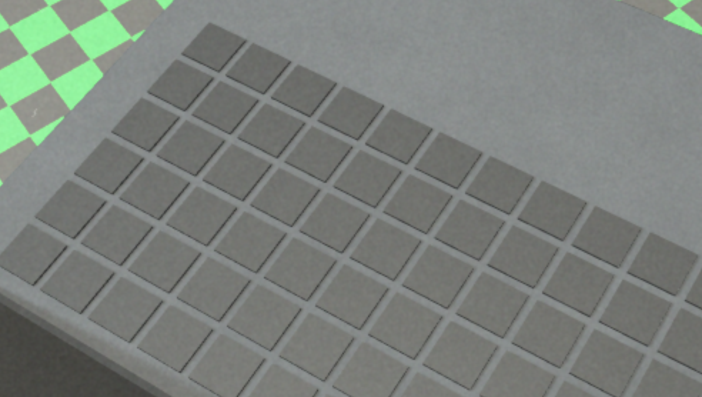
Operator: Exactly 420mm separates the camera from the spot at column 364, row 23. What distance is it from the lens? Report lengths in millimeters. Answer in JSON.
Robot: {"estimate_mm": 420}
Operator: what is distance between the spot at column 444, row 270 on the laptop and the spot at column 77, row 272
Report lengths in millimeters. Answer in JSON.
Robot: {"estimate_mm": 114}
